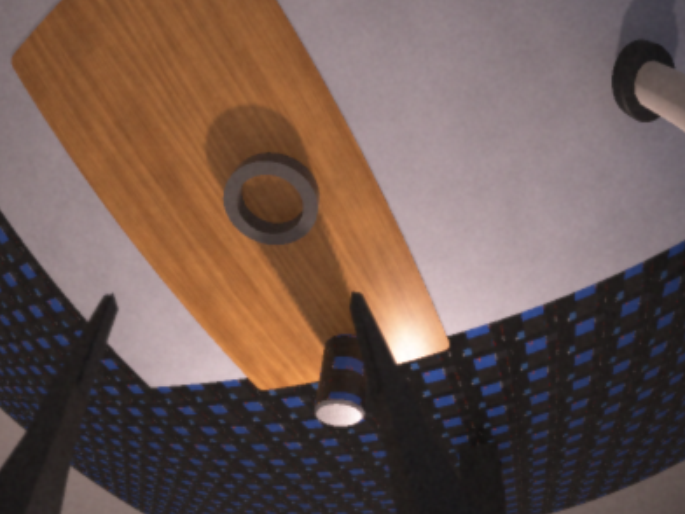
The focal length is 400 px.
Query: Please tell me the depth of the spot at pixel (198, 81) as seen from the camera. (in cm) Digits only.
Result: 37.3
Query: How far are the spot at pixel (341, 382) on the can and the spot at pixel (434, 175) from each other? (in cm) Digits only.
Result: 28.2
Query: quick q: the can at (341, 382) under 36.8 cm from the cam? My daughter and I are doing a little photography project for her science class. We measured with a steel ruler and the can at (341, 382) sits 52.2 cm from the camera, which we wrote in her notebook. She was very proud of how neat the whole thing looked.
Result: No
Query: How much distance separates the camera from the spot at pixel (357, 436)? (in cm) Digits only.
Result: 216.7
